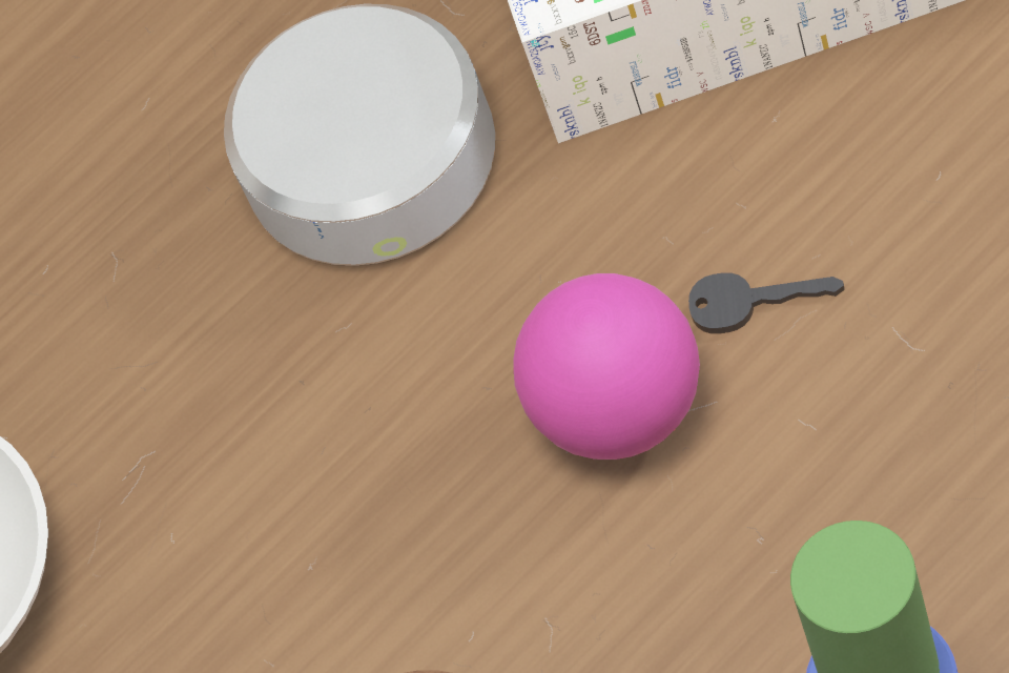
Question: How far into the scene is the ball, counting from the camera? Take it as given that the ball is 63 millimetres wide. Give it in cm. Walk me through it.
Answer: Real size ≈ 6.3 cm (given)
Endpoints: (513, 366), (699, 366)
Apparent size = 699 − 513 = 186 px
Focal length ≈ 3420 px
Depth = focal length × real size ÷ apparent size = 3420 × 6.3 ÷ 186 = 115.8 cm
